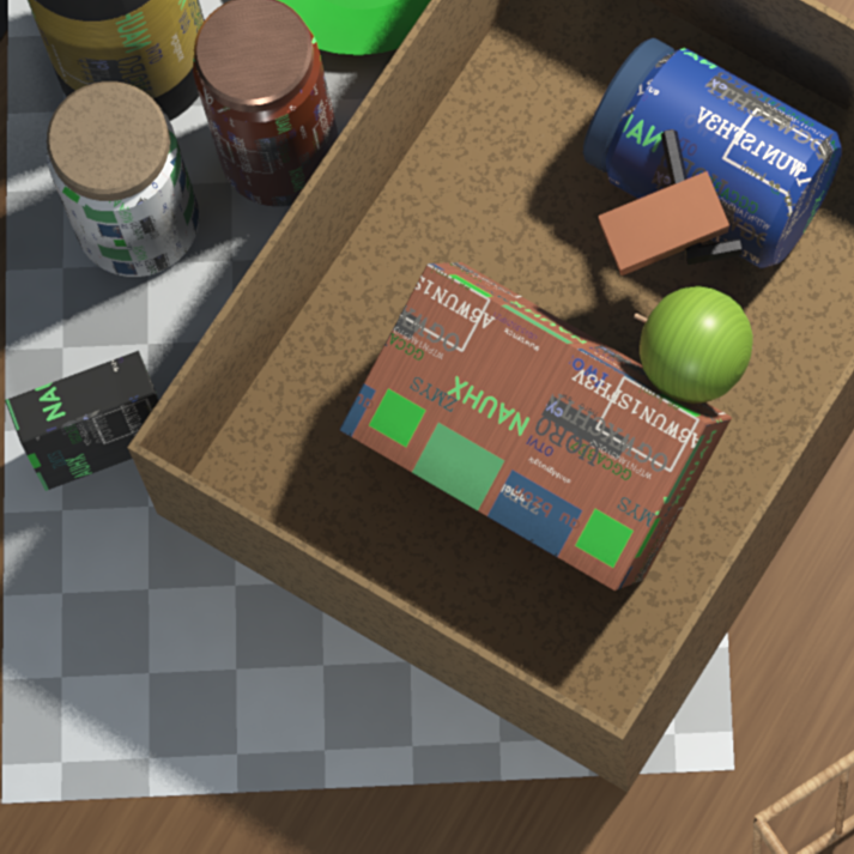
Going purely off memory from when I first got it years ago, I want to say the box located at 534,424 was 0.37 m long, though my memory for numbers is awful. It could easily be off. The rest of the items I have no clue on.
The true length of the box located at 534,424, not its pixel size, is 0.18 m.
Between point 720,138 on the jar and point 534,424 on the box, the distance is 0.19 m.
